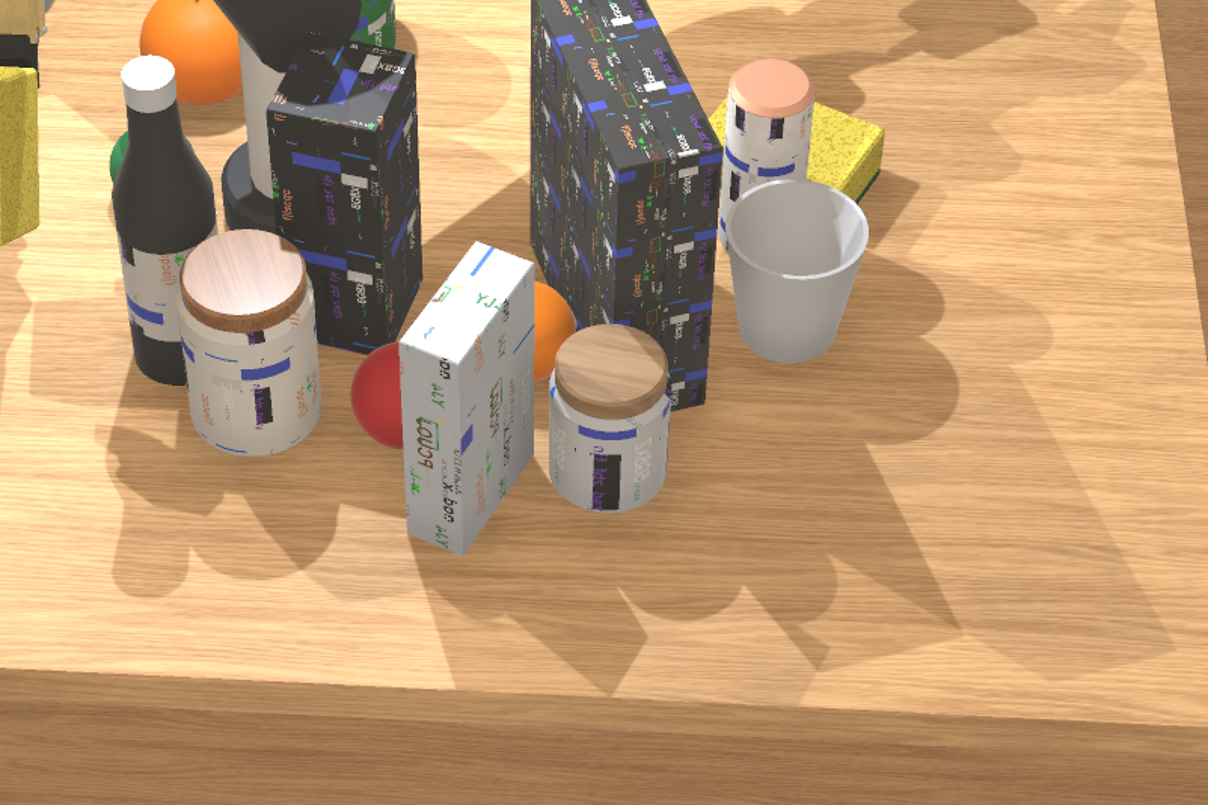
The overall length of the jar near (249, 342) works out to 0.5 feet.
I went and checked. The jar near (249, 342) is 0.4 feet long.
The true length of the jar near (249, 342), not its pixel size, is 0.4 feet.
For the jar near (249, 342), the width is 0.2 feet.
